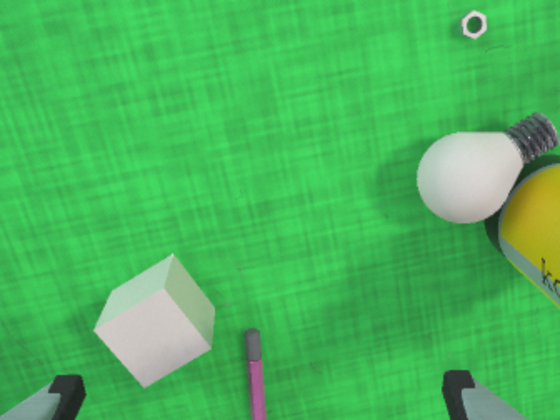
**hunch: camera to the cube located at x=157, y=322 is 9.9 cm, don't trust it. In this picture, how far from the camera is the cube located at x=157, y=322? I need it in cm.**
About 22.4 cm.

